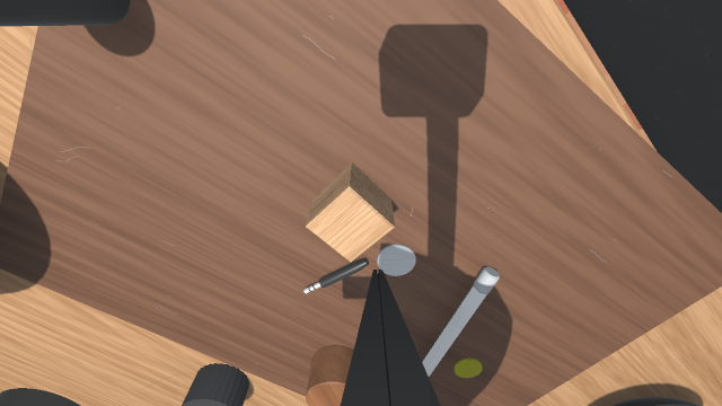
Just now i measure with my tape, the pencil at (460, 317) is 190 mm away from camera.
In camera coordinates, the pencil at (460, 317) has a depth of 190 mm.
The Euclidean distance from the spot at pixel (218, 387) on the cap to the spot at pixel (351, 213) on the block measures 163 mm.
